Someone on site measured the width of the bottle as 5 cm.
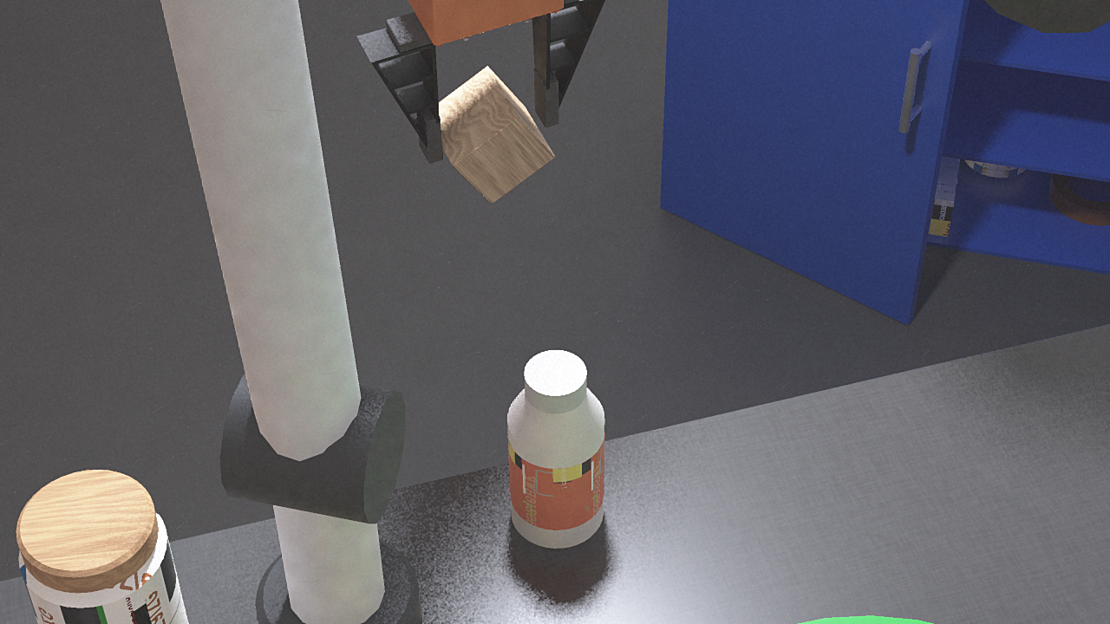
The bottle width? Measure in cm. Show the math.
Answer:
Physical size ~ 5.0 cm (from the question)
So the width is 5.0 cm.
